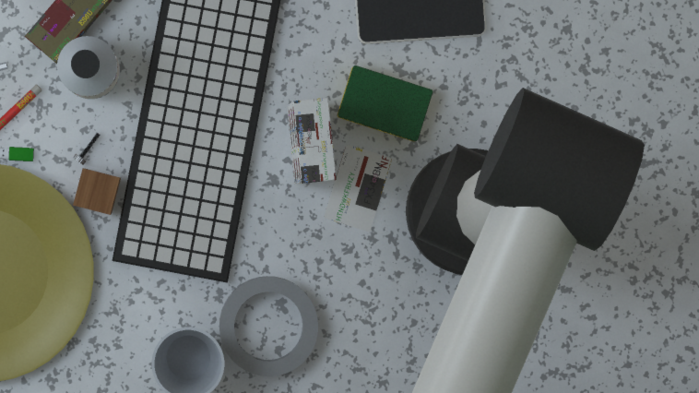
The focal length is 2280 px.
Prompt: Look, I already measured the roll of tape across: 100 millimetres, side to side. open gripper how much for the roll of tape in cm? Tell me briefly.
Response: Using the given value, 10 centimeters.

